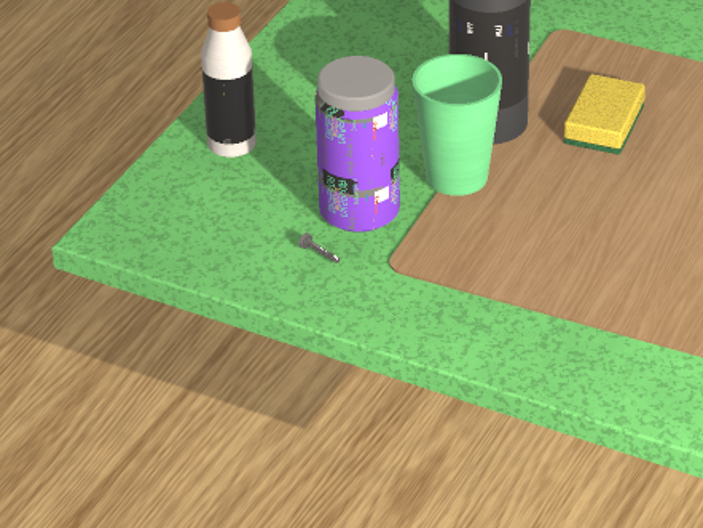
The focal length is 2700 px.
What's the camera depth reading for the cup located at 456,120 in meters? 2.43 metres.
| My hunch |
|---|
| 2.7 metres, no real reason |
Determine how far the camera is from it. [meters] 2.43 metres.
